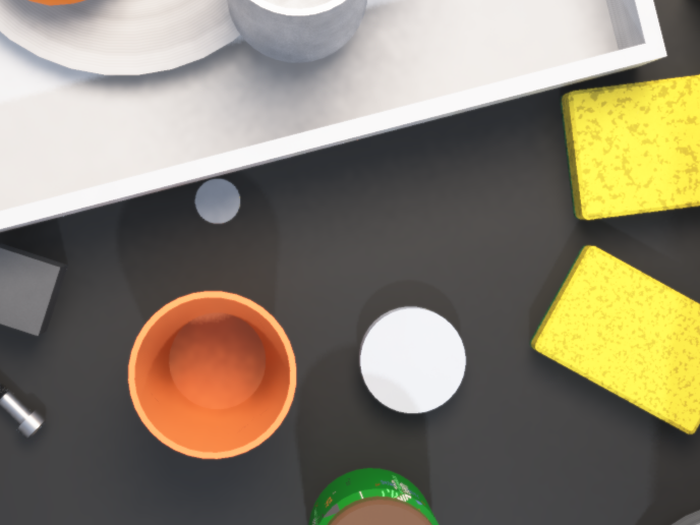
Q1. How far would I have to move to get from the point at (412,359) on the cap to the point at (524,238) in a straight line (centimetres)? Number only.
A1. 9.1

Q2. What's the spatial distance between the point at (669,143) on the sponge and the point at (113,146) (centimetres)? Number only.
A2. 29.3

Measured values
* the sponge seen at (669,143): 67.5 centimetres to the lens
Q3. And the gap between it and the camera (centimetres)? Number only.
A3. 67.5

